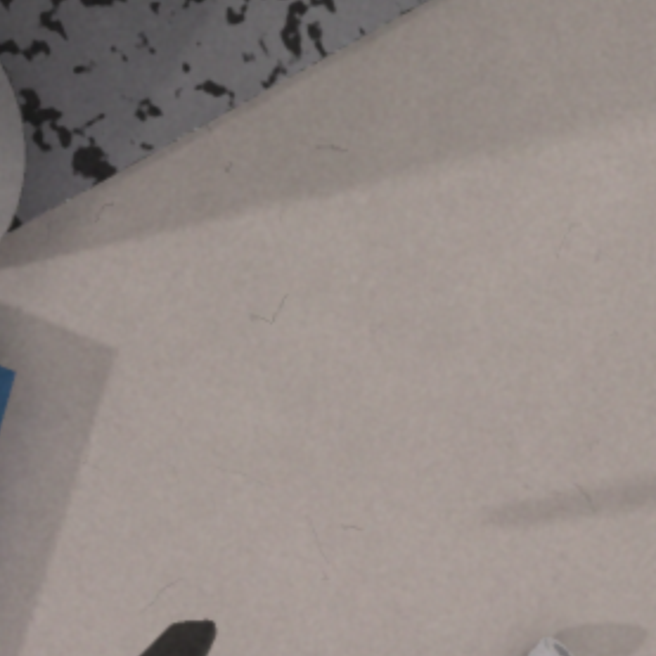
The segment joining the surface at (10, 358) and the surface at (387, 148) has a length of 8.2 cm.
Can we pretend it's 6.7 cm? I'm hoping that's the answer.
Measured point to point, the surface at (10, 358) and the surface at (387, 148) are 8.2 cm apart.
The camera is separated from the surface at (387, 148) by 14.6 cm.
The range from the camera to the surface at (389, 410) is 15.4 cm.
